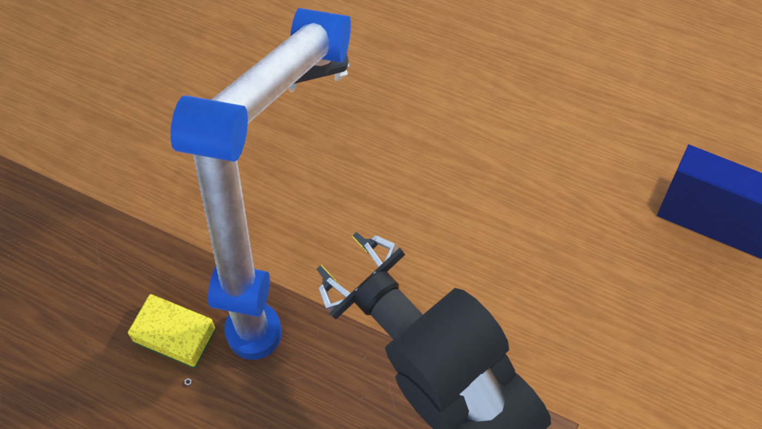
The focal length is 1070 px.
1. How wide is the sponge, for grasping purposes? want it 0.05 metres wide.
0.08 metres
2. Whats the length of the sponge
0.12 metres
